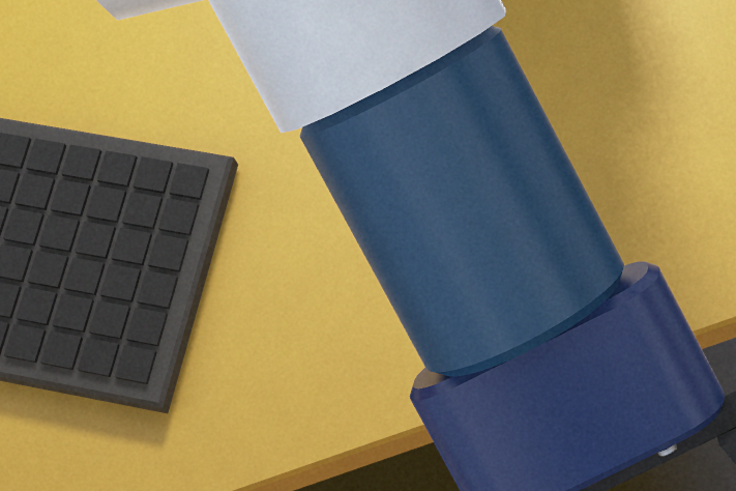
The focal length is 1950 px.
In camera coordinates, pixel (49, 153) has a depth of 981mm.
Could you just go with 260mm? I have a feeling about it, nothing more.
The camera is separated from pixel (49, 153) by 981mm.
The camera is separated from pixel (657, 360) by 466mm.
